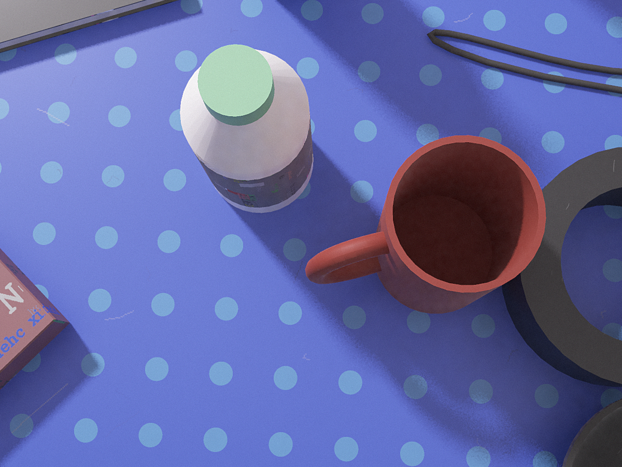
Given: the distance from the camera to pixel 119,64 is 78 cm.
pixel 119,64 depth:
78 cm.
